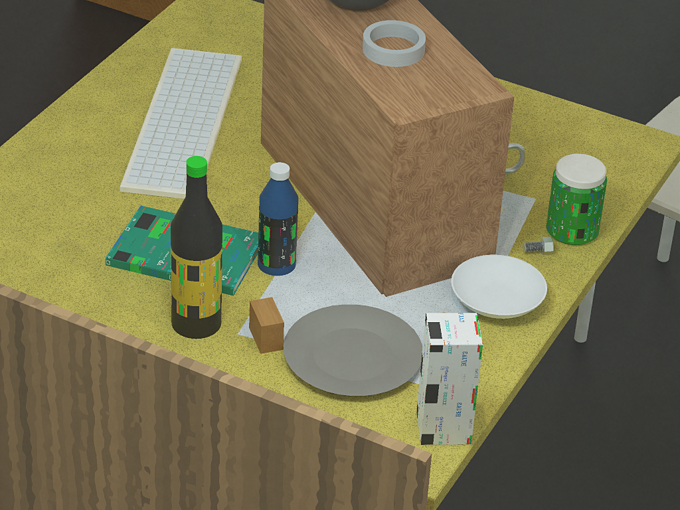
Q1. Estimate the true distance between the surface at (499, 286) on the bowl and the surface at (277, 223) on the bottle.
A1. approx. 0.37 meters

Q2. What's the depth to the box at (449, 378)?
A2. approx. 2.78 meters

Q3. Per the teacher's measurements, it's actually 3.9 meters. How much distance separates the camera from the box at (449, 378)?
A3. 3.9 meters

